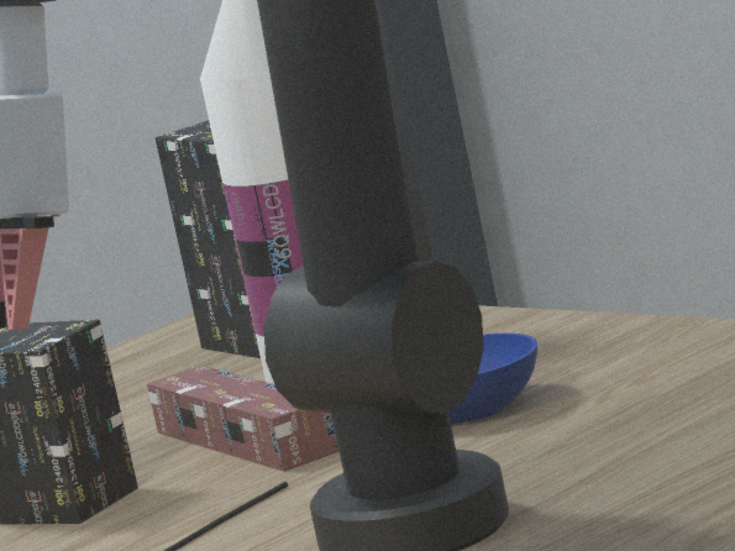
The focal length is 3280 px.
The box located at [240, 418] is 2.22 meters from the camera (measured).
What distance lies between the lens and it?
The depth is 2.22 meters.
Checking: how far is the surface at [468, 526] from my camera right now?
The depth is 1.95 meters.
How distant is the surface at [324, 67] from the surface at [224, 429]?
0.42 meters
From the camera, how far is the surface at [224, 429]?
2.25 meters.
